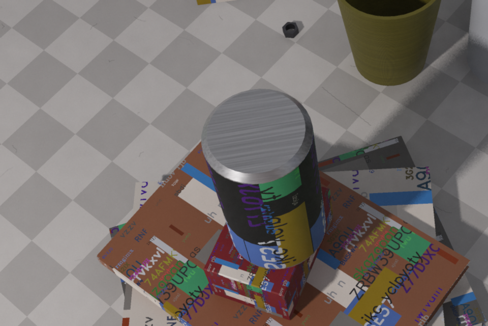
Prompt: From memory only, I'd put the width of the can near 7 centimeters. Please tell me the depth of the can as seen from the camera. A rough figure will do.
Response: 53 centimeters

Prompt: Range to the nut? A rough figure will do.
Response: 84 centimeters

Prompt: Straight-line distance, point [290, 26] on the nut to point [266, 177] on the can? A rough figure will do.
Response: 34 centimeters

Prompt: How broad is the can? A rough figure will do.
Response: 6 centimeters

